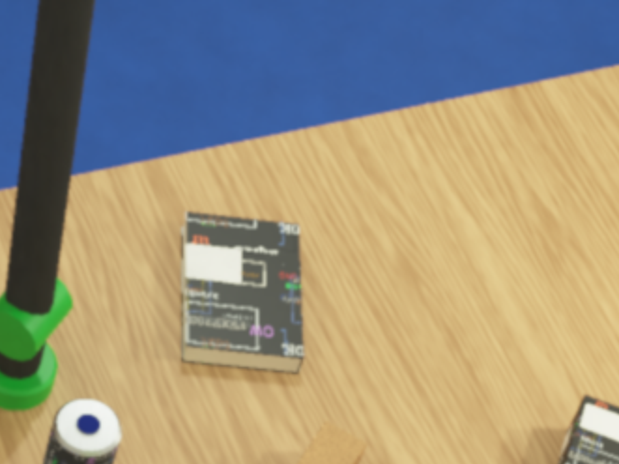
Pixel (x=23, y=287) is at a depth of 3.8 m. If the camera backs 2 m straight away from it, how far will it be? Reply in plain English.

Going by the figure you gave, it's 5.8 m.

